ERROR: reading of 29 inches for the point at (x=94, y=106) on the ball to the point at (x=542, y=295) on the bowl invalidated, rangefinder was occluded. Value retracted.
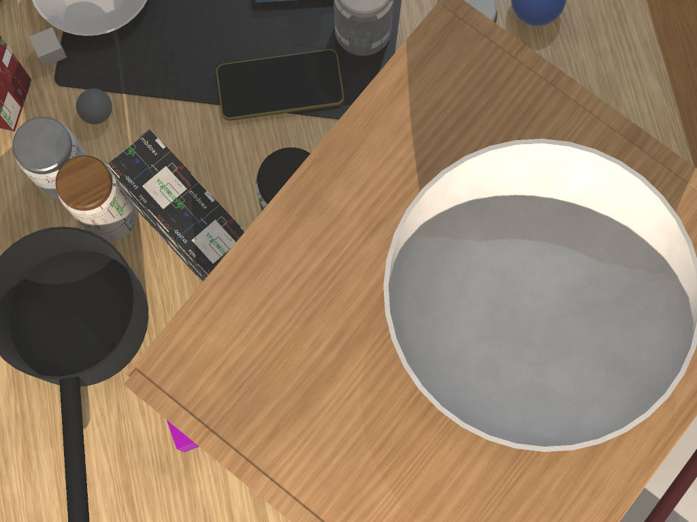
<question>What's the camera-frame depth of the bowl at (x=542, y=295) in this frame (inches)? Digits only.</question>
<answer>29.4</answer>
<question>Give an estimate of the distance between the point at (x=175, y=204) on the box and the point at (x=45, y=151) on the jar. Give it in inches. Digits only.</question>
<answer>7.6</answer>
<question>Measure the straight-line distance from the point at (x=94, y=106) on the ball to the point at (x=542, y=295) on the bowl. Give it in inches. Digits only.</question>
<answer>31.6</answer>
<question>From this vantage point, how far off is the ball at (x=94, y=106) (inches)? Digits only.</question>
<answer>55</answer>
